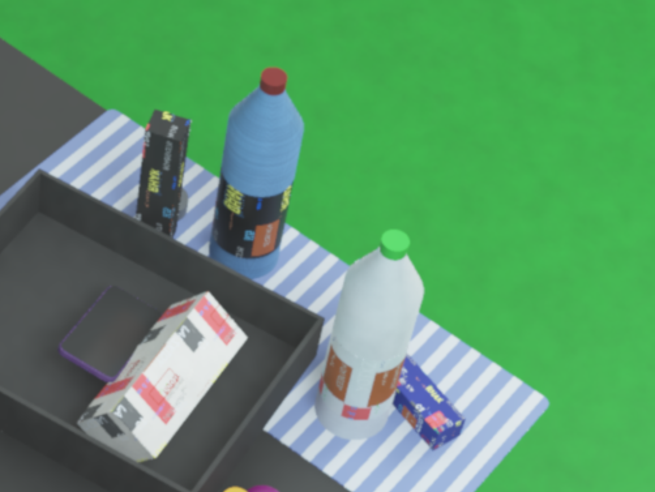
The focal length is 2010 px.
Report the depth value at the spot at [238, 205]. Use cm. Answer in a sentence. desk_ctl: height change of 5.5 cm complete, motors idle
That's 237 cm.
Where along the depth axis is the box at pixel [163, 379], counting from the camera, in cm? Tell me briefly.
About 224 cm.
